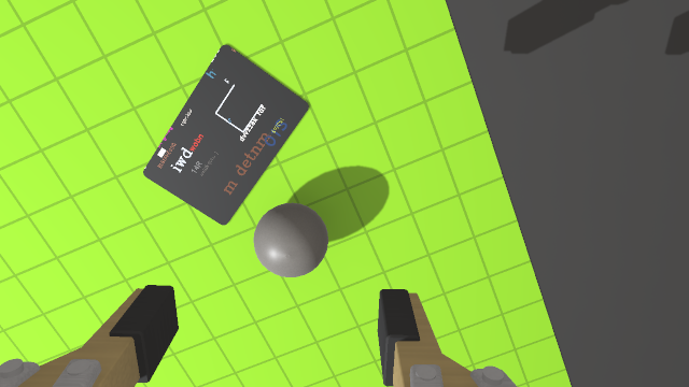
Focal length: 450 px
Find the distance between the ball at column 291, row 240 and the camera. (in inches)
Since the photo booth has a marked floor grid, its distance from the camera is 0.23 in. I think there's been a mix-up: it looks like 8.8 in, not 0.23 in.
